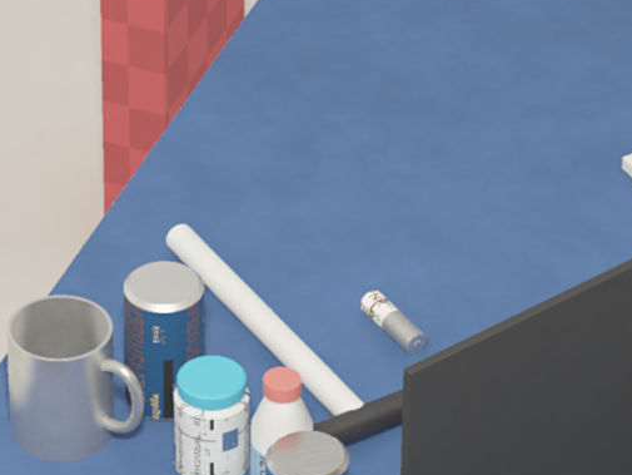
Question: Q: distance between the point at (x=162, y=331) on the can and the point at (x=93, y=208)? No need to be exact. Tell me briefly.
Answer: My estimate is 166 cm.

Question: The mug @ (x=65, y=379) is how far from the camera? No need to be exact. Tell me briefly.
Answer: That's 405 cm.

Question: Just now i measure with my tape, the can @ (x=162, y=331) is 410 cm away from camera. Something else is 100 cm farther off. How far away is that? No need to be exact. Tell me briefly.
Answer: It works out to 510 cm.

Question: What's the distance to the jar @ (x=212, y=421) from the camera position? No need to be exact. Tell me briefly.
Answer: 405 cm from the camera.

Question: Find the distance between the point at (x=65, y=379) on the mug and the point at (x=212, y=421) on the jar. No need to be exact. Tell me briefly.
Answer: I get 13 cm.

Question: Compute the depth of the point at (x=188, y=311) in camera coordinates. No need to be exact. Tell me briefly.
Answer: Depth: 410 cm.

